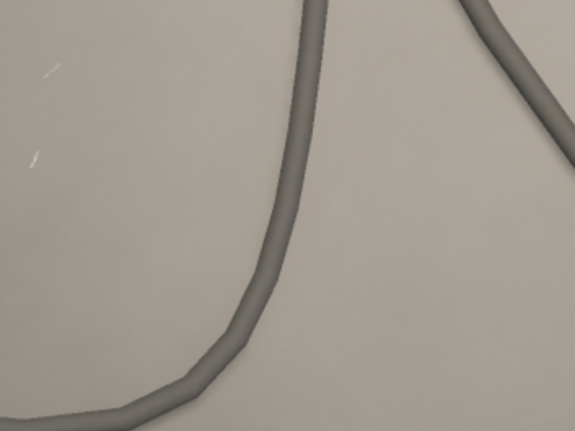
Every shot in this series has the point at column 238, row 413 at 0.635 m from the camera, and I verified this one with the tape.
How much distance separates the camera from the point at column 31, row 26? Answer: 0.645 m.
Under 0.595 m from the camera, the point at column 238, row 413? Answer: No.
